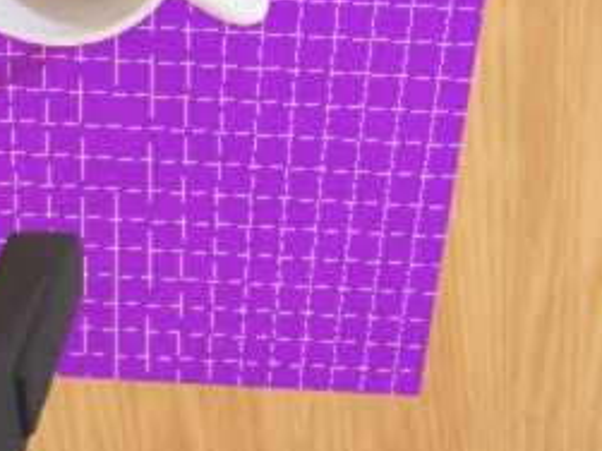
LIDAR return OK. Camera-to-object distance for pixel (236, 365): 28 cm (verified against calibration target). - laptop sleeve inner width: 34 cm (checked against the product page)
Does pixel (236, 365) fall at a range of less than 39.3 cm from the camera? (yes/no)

yes

